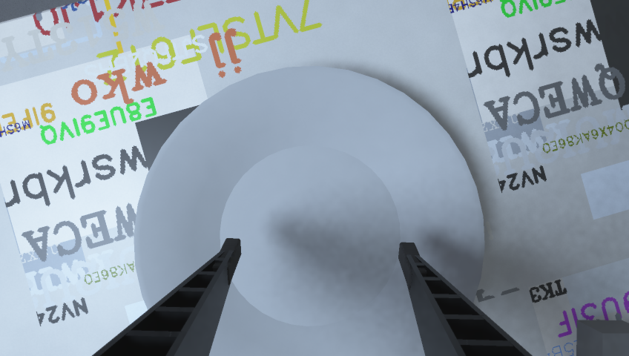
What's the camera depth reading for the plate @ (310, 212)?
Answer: 20.6 centimetres
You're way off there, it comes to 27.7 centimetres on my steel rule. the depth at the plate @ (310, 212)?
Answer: 27.7 centimetres
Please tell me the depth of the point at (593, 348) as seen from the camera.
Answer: 27 centimetres
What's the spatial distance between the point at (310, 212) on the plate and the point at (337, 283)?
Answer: 5.4 centimetres
